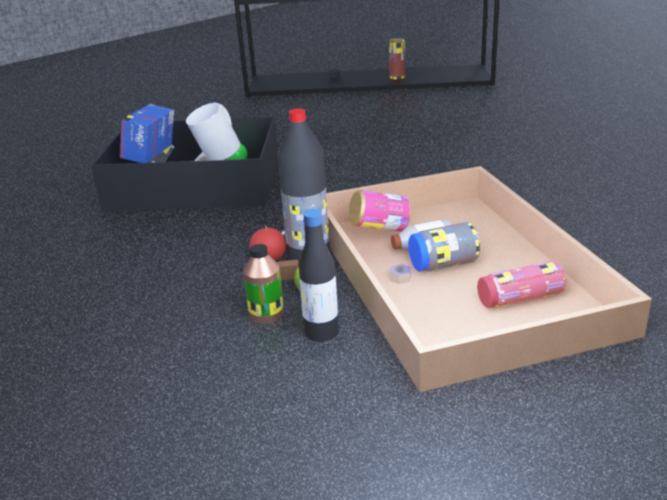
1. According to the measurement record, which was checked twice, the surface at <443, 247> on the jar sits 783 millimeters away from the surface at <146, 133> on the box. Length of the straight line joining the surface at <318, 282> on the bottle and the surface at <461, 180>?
about 612 millimeters
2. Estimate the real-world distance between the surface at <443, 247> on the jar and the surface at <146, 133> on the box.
783 millimeters
